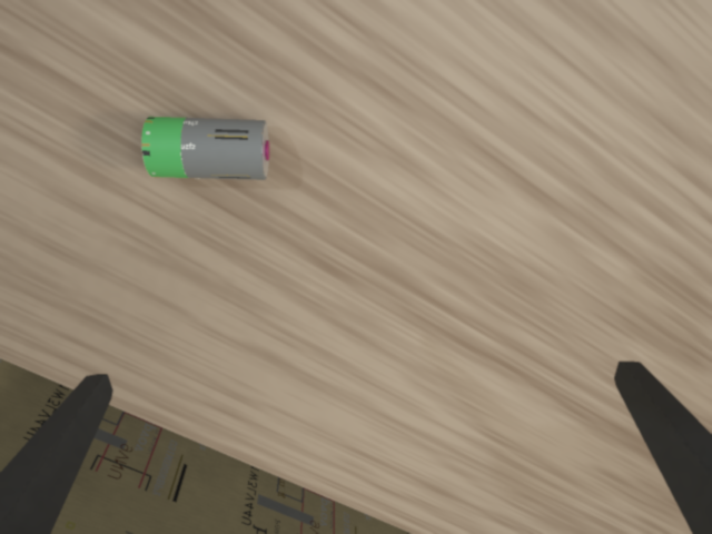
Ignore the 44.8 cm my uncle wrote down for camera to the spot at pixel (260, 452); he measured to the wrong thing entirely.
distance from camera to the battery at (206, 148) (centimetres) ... 22.8
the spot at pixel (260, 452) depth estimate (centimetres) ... 34.7
